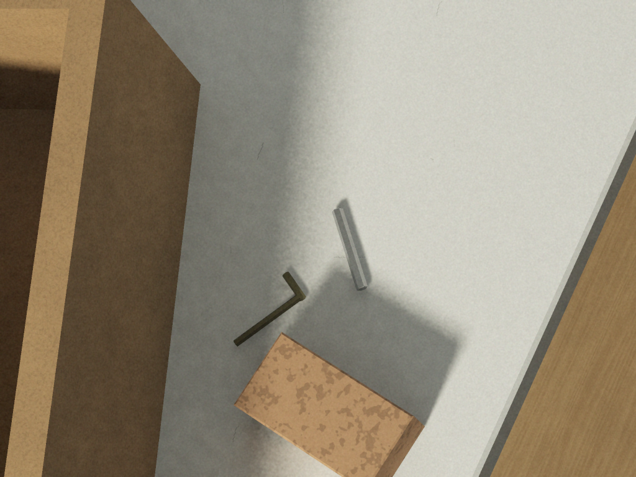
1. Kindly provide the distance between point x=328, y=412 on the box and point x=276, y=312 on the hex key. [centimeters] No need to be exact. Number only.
6
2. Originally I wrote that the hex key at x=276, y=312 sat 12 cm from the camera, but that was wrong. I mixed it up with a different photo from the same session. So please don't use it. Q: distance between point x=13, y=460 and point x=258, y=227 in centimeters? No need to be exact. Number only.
17
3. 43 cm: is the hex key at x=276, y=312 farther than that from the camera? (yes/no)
yes
